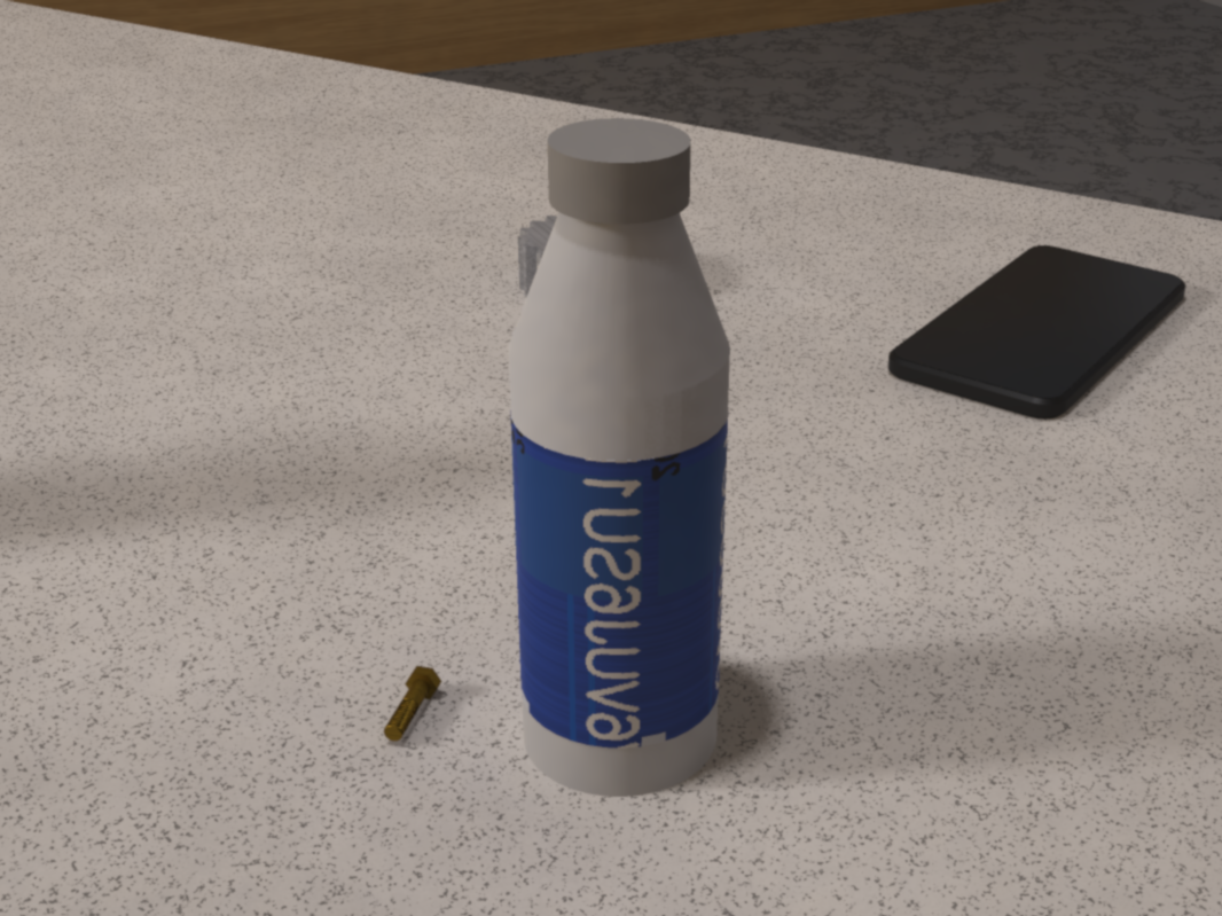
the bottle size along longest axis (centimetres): 16.1
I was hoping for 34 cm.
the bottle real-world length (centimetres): 16.1
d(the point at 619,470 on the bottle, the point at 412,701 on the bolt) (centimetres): 10.5
